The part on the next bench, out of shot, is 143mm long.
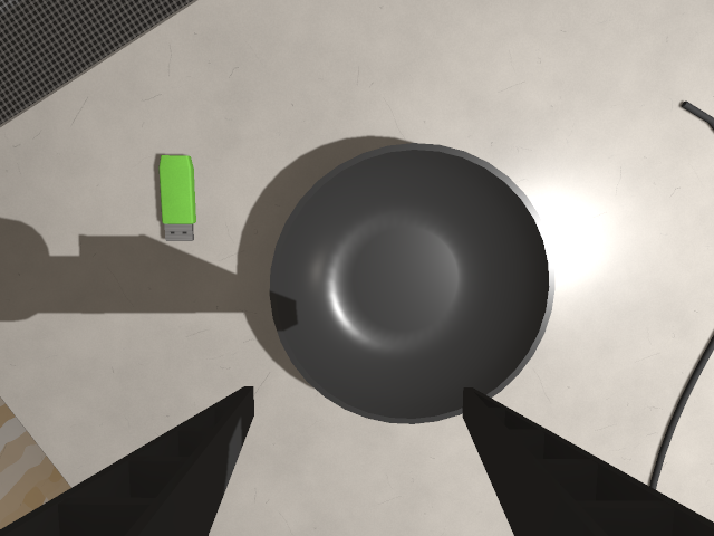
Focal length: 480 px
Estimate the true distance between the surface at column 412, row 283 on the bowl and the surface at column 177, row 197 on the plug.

Around 130mm.

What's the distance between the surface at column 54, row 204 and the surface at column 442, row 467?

Around 259mm.

